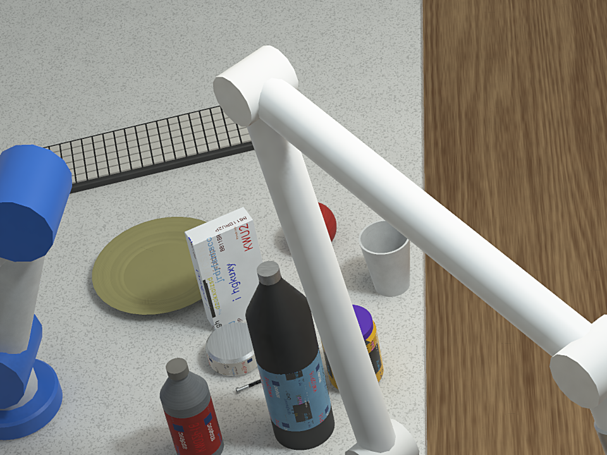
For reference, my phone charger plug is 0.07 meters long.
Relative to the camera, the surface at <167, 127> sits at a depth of 3.19 meters.
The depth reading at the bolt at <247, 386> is 2.72 meters.
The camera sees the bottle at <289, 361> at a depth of 2.5 meters.
